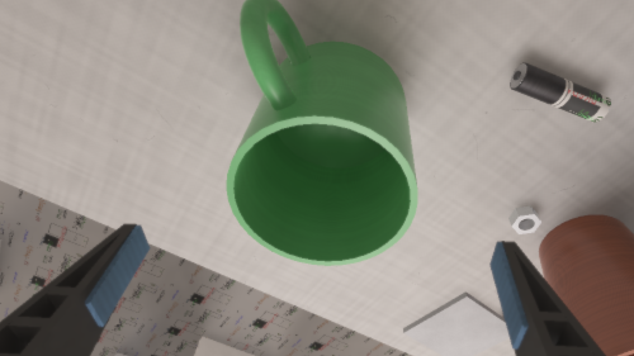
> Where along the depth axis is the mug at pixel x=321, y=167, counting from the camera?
25.4 centimetres.
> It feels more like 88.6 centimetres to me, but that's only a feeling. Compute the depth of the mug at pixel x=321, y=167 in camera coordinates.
25.4 centimetres.
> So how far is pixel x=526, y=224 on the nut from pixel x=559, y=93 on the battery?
9.9 centimetres.
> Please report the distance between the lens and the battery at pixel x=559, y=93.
20 centimetres.
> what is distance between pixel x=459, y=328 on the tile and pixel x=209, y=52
27.9 centimetres.
